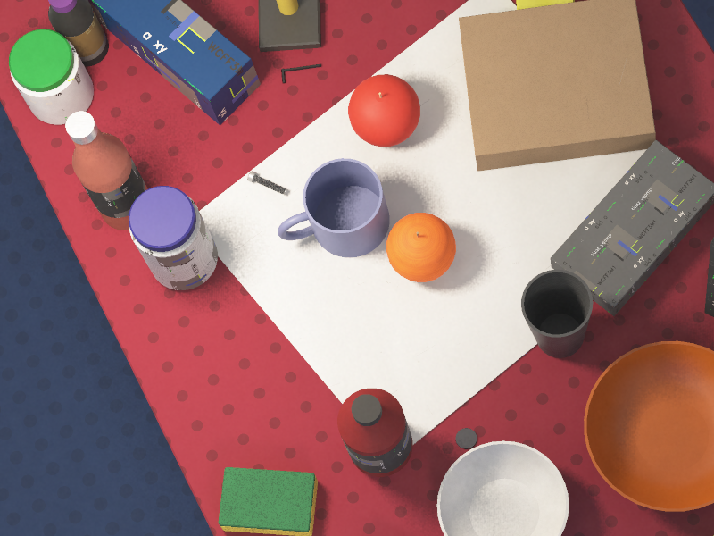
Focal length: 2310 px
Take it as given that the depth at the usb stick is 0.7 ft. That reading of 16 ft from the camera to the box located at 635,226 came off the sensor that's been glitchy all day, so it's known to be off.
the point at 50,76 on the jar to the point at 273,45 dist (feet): 0.8
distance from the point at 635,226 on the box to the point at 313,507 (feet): 1.5
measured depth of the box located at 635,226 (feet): 8.1
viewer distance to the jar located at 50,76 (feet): 8.3
